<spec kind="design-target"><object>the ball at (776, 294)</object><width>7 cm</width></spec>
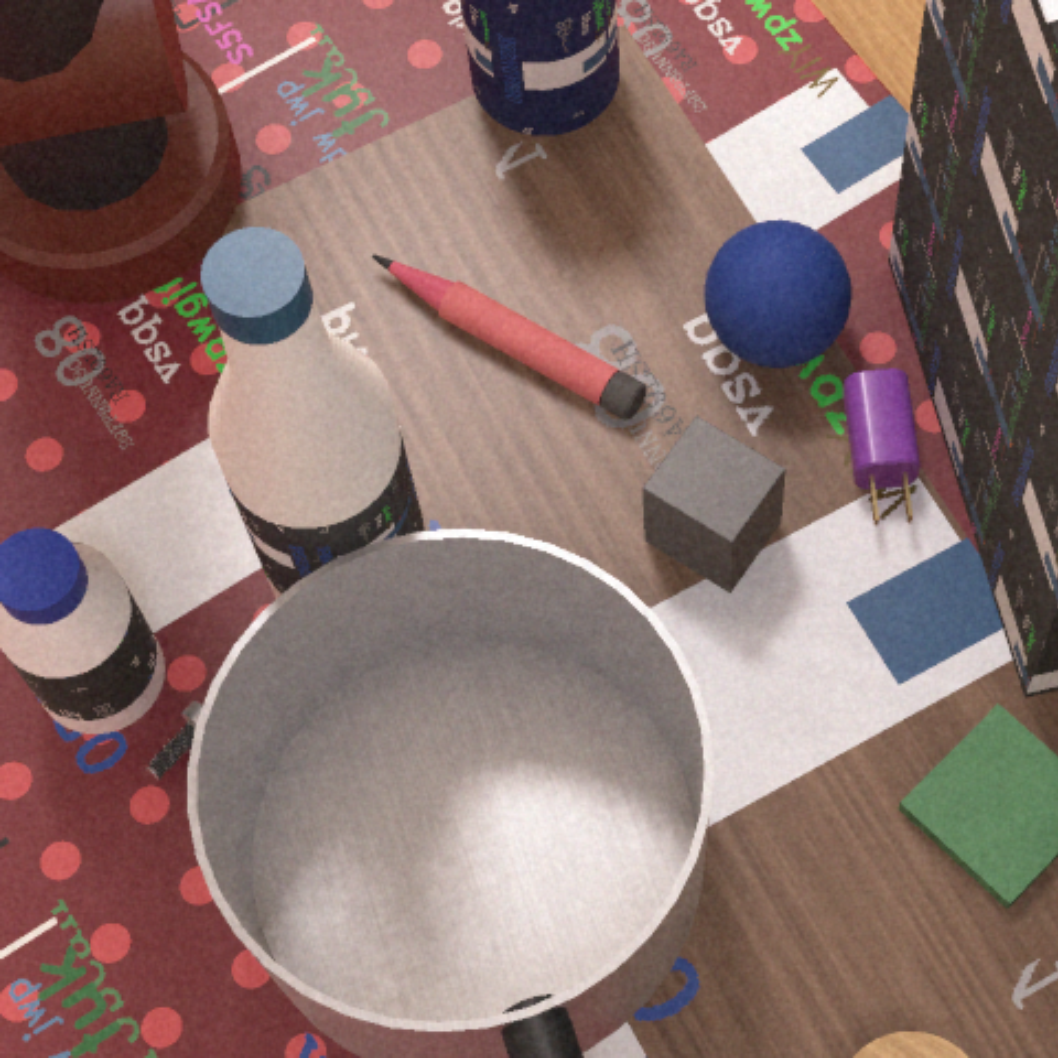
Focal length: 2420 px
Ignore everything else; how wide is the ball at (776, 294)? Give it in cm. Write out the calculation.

Depth ~ 91.5 cm
Edges: (706, 294), (851, 294)
Size in pixels = 851 - 706 = 145 px
True size = depth * size in pixels / focal length = 91.5 * 145 / 2420 = 5.5 cm
